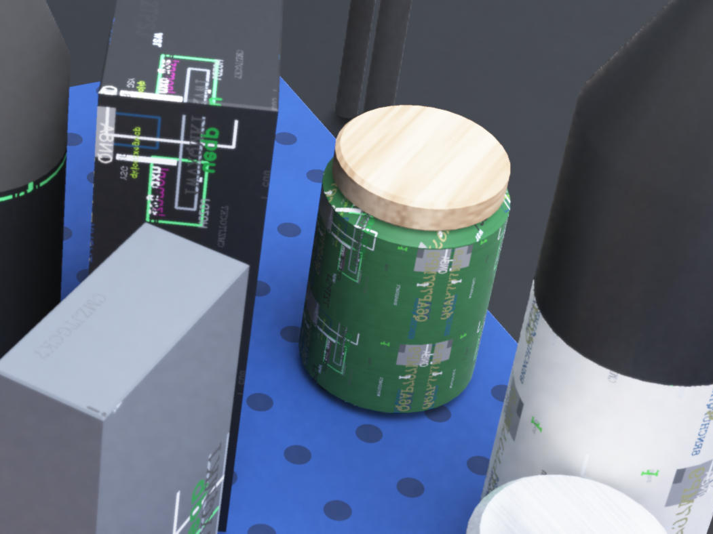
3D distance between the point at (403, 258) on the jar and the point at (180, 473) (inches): 7.2
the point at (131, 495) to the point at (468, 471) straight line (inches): 10
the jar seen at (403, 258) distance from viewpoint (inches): 30.8
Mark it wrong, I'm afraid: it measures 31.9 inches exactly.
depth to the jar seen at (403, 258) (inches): 31.9
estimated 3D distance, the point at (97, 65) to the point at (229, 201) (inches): 63.8
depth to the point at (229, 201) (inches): 27.3
